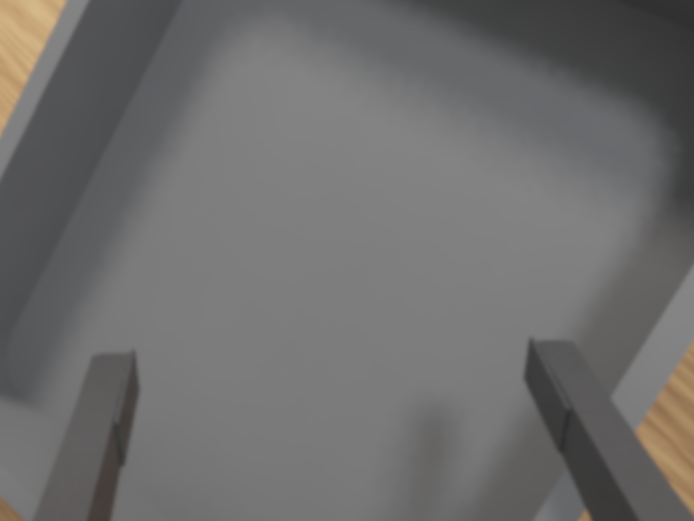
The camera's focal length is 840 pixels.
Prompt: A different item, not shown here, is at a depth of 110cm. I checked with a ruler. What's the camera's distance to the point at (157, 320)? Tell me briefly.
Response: The distance between the lens and the point at (157, 320) is 21cm.

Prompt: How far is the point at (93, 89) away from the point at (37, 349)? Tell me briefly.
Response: The distance from the point at (93, 89) to the point at (37, 349) is 7.2cm.

